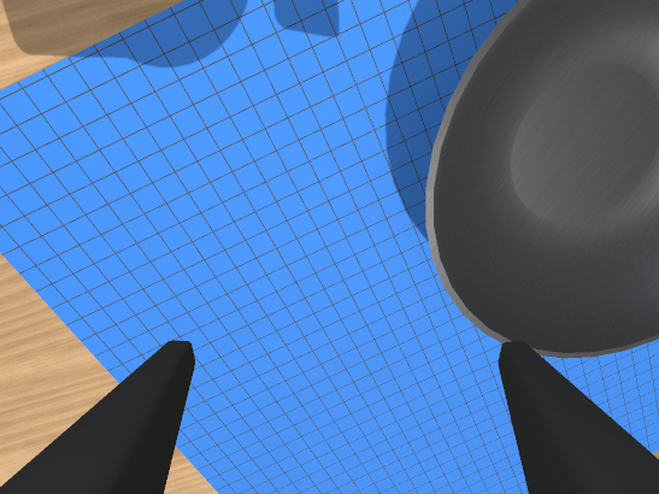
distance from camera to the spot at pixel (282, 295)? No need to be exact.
0.25 m.
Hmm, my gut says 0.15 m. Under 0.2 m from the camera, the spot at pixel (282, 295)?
No.
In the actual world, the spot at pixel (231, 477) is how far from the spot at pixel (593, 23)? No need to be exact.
0.29 m.
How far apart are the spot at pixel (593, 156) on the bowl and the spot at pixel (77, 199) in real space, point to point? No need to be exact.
0.22 m.
